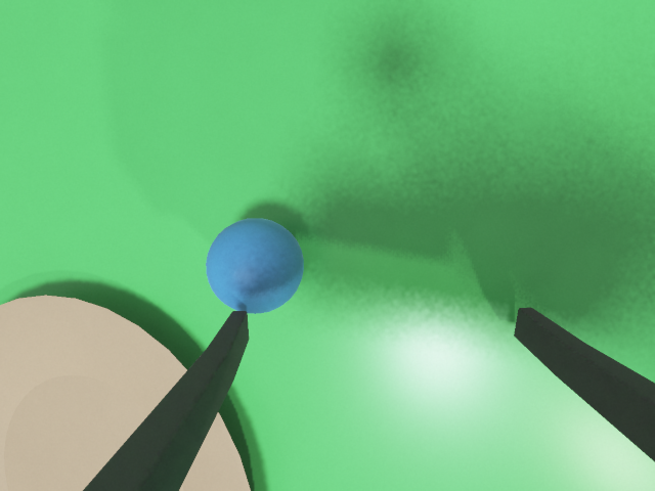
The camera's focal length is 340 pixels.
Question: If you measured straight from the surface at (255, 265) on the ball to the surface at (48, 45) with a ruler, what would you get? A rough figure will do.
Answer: 18 centimetres

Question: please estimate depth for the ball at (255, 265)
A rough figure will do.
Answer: 12 centimetres

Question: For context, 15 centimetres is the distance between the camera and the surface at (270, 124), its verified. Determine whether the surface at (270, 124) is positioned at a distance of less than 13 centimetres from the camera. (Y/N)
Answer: N

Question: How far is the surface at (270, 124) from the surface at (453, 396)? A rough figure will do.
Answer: 14 centimetres

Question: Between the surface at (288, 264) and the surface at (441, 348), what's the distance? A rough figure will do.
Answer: 7 centimetres

